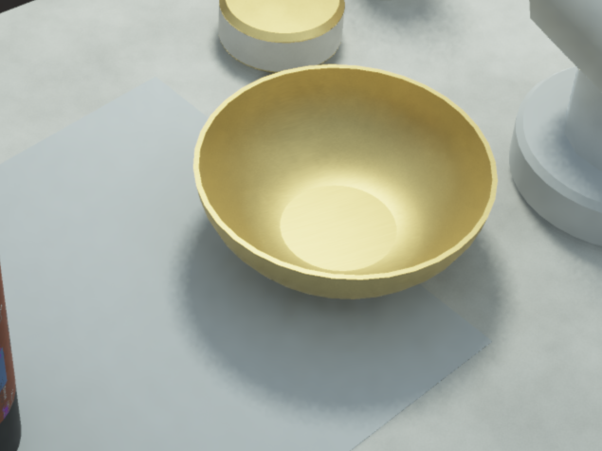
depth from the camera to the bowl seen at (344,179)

0.964 m

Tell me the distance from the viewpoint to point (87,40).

1.05 m

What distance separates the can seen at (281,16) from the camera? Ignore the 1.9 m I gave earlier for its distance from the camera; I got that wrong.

1.023 m

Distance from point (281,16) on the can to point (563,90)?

0.19 m

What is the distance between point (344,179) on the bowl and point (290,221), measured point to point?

0.05 m

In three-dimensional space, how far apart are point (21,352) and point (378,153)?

0.259 m

